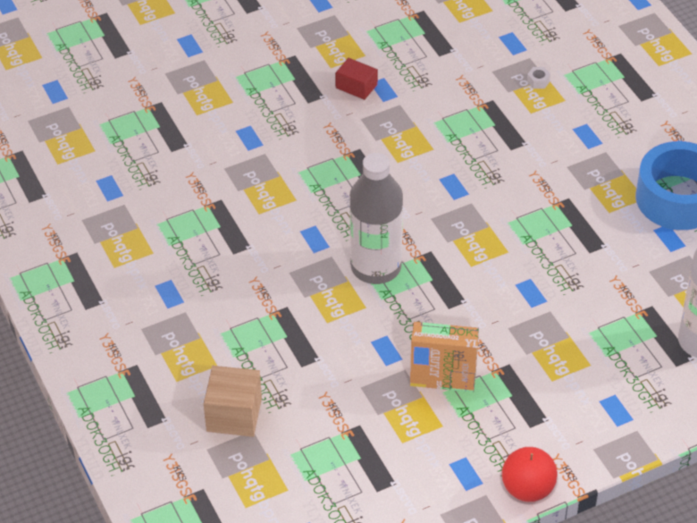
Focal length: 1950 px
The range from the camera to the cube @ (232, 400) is 2.13 m.
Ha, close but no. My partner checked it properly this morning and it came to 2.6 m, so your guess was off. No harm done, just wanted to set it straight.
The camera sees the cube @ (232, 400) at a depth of 2.6 m.
